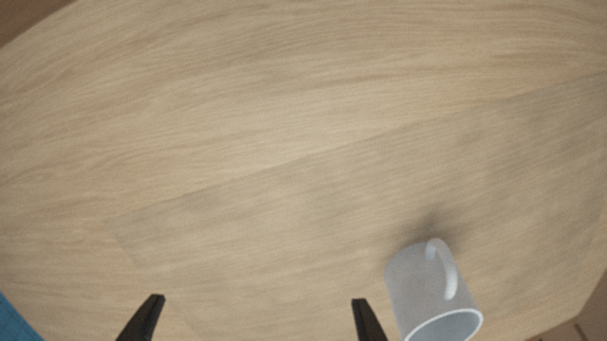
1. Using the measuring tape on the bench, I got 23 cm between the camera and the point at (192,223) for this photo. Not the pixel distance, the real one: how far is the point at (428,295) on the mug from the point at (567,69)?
20.8 cm
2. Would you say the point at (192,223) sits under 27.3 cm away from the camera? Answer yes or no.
yes
